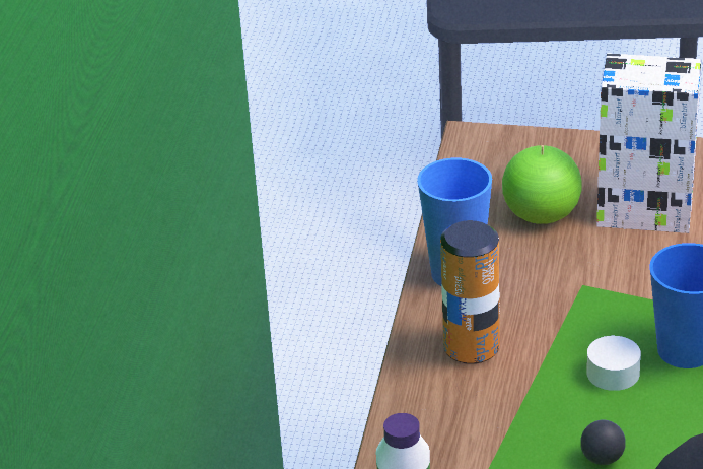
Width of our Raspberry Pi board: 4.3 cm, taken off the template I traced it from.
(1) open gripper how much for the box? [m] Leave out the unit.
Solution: 0.09
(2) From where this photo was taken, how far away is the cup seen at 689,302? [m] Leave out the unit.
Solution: 1.86
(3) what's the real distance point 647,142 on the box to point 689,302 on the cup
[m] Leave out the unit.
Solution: 0.23
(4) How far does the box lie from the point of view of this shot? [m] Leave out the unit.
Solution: 2.02
